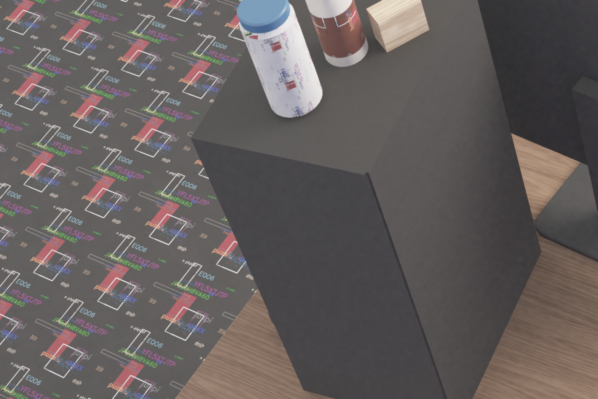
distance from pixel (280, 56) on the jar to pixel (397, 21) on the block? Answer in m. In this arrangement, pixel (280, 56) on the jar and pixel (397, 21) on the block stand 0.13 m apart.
I get 0.13 m.
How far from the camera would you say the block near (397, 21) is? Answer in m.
1.71 m.
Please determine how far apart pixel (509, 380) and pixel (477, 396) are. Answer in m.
Straight line: 0.04 m.
